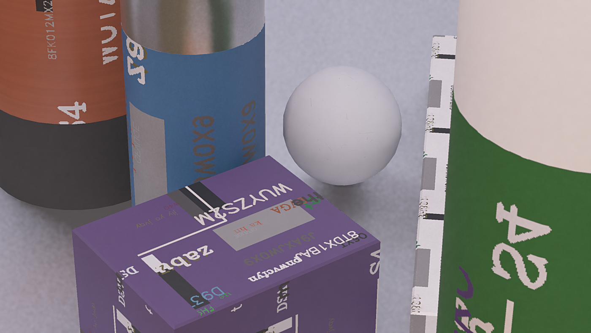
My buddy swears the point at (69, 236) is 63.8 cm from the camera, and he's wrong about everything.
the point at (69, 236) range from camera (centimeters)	63.2
